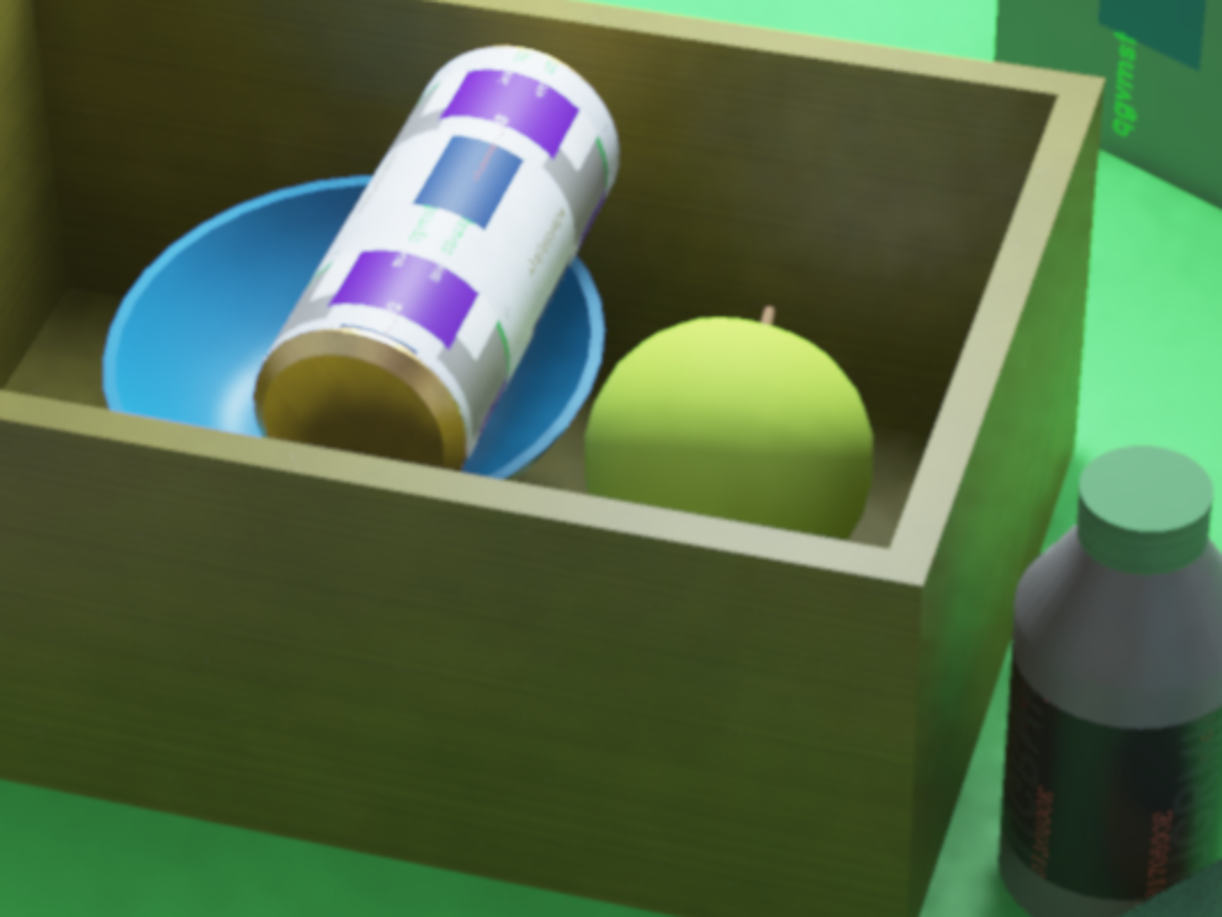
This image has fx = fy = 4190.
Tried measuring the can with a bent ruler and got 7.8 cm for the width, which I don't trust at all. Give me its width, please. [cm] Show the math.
Depth ≈ 100.5 cm
Endpoints: (351, 218), (540, 318)
Size in pixels = √((540 − 351)² + (318 − 218)²) = 214 px
Physical size = depth × size in pixels ÷ focal length = 100.5 × 214 ÷ 4190 = 5.1 cm
